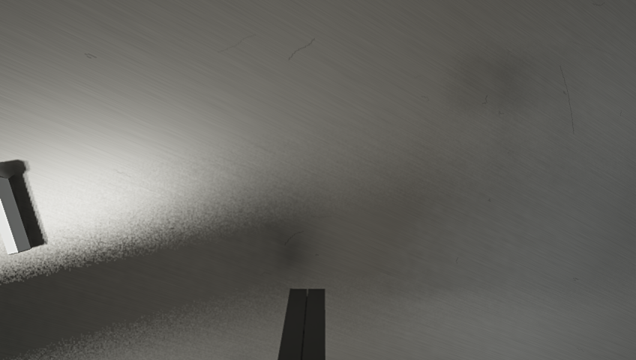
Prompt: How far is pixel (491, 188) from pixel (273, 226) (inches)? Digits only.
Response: 6.5

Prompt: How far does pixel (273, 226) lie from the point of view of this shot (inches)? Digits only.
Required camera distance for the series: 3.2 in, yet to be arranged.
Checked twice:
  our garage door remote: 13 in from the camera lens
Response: 6.2

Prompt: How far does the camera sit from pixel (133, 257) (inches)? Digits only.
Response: 5.7

